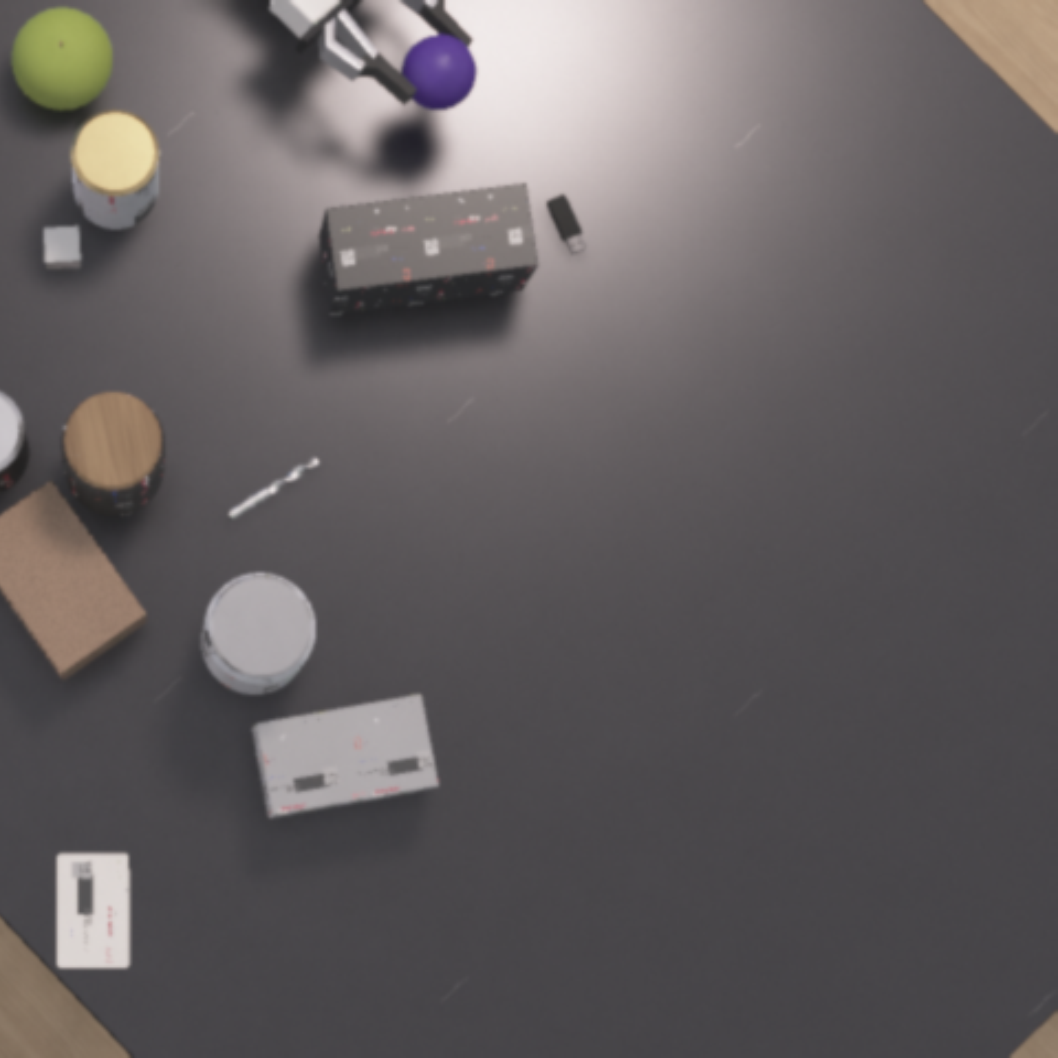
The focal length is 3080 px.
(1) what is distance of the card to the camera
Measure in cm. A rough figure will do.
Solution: Around 235 cm.
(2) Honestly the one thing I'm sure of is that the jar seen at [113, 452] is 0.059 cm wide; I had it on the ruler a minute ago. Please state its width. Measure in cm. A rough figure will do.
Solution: About 7 cm, going by the photo. Is 0.059 cm a typo?
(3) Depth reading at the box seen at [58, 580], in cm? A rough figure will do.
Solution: About 230 cm from the camera.
